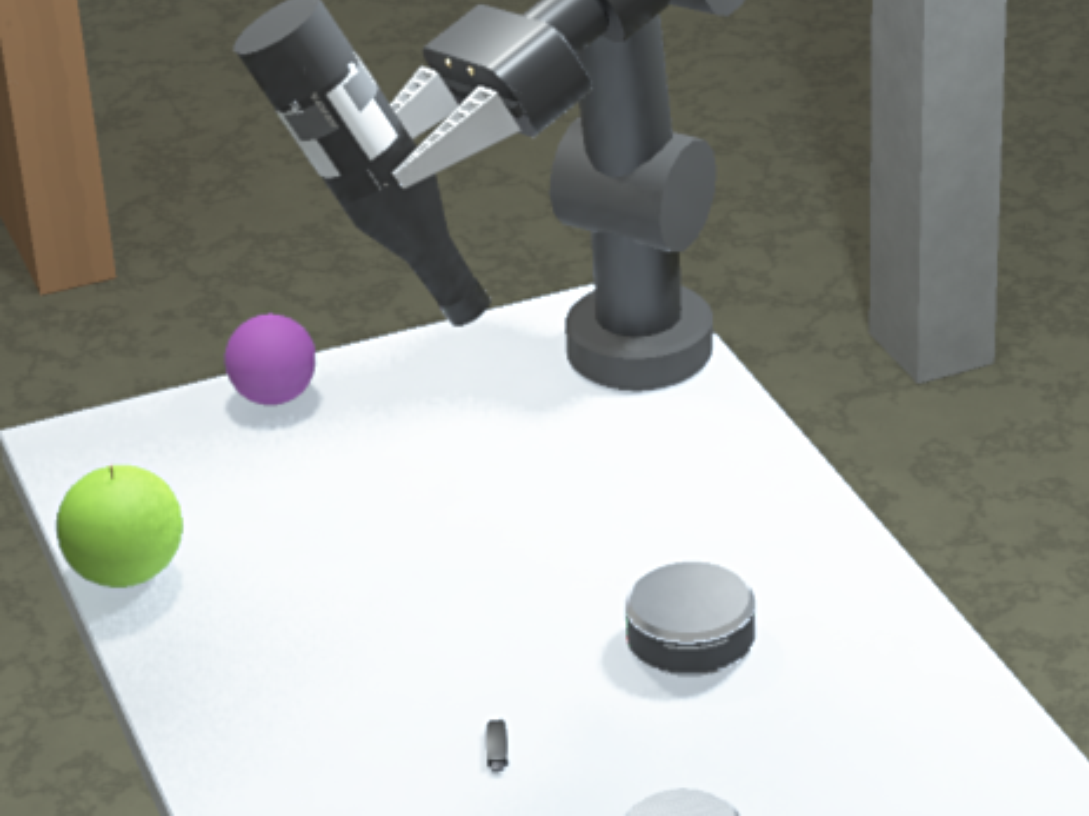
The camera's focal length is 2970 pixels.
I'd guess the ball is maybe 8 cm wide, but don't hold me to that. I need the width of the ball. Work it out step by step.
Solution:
Distance from the camera ≈ 215.4 cm
Edge pixels: (238, 391), (301, 328)
Apparent span = sqrt((301 - 238)^2 + (391 - 328)^2) = 89 px
True span = distance from the camera * apparent span / focal length = 215.4 * 89 / 2970 = 6.5 cm
